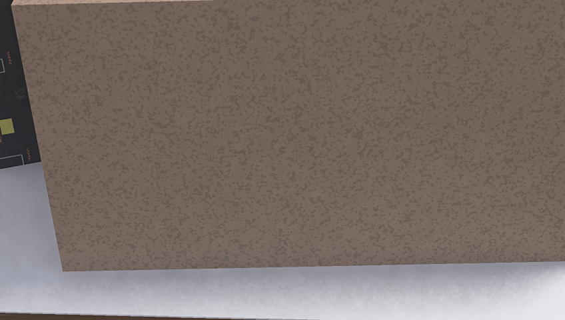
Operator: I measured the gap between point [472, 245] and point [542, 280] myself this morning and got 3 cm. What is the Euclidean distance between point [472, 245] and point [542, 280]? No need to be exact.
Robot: 3 cm
